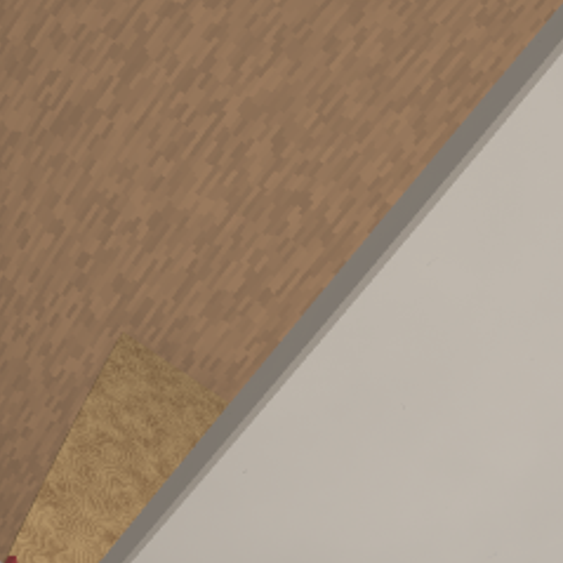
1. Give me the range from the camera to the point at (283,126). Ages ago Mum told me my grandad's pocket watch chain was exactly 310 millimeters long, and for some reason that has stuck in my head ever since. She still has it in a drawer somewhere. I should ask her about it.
1060 millimeters
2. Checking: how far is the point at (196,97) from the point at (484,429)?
940 millimeters
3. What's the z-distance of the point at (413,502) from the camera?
207 millimeters
